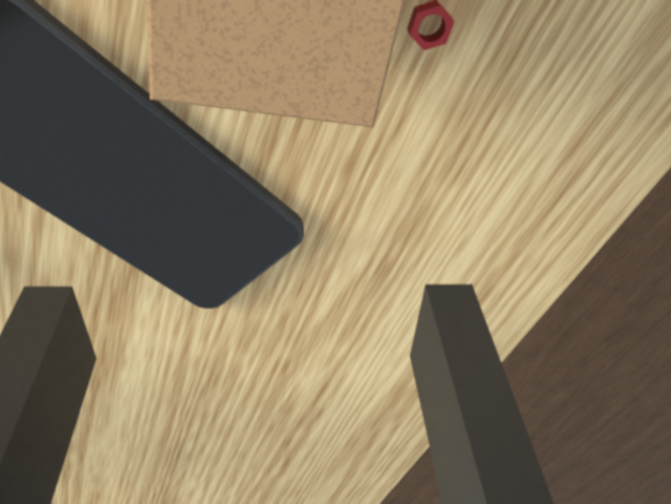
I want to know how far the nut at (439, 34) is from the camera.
around 7.6 in
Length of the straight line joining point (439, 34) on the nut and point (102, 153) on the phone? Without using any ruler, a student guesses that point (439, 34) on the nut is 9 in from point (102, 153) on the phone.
around 5.1 in
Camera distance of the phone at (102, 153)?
around 8.1 in
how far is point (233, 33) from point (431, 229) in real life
around 6 in
